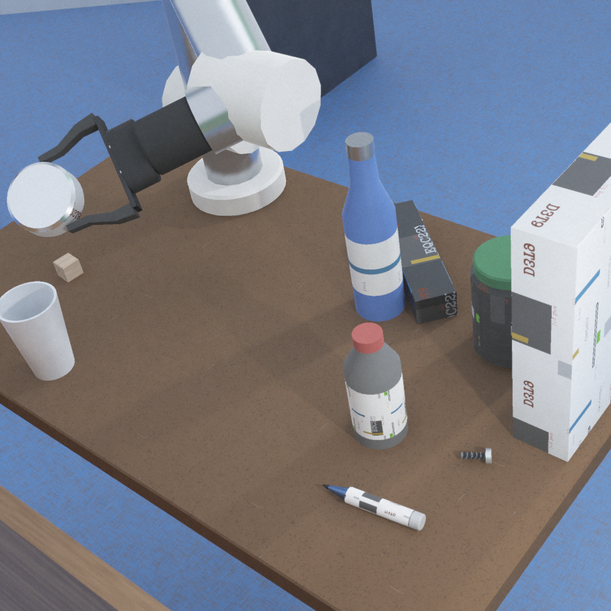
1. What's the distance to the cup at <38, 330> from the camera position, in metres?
1.085 m
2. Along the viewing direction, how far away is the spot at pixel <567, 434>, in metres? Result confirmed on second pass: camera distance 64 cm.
0.64 m
